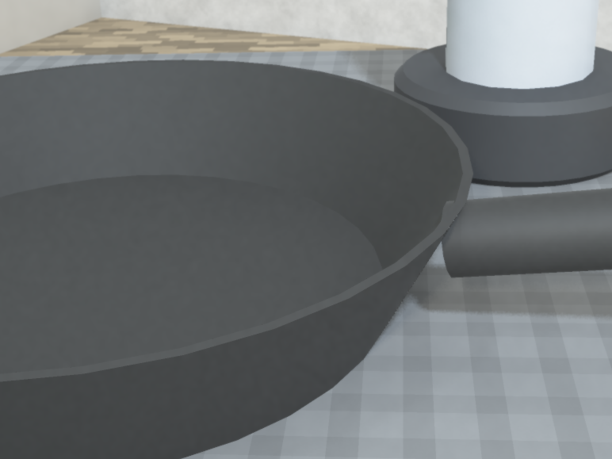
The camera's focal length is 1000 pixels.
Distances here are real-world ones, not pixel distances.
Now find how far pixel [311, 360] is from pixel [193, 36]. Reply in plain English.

It's about 340.7 centimetres.

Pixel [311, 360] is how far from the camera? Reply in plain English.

Maybe 24.5 centimetres.

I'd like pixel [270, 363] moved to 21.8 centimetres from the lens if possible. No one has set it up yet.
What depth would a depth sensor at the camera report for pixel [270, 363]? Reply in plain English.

It's about 23.2 centimetres away.

